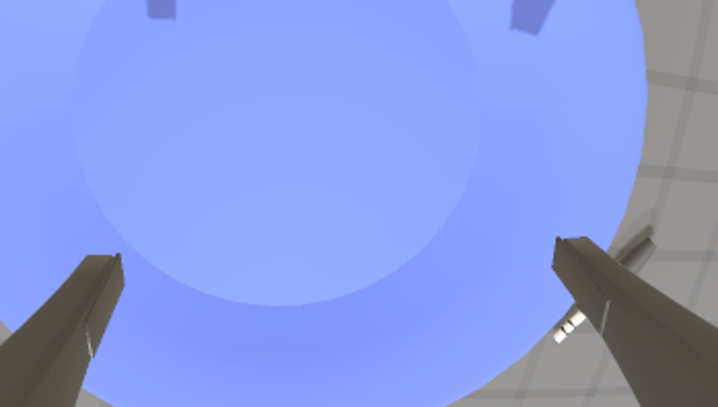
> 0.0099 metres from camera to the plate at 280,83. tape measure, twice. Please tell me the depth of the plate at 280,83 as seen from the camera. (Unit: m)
0.0099 metres can't be right. It looks like about 0.179 metres.
